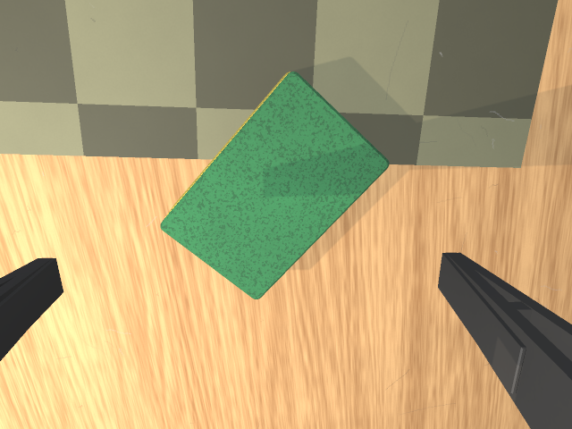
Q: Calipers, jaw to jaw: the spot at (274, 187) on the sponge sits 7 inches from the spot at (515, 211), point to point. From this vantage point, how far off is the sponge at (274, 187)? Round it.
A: Approximately 9 inches.
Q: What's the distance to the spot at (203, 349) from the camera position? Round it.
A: Approximately 12 inches.
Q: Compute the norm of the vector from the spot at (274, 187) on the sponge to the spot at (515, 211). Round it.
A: 7 inches.
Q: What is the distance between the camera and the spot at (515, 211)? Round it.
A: Approximately 11 inches.
